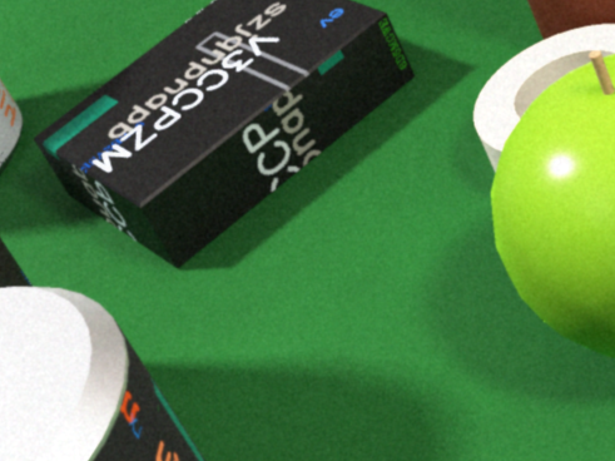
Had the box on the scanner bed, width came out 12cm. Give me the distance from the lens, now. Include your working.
Physical span = 12.0 cm (your figure)
Opposite edges: (94, 212), (355, 1)
Span in the image = sqrt((355 - 94)^2 + (212 - 1)^2) = 336 px
Focal length: about 1700 px
Depth = focal length * physical span / span in the image = 1700 * 12.0 / 336 = 60.7 cm
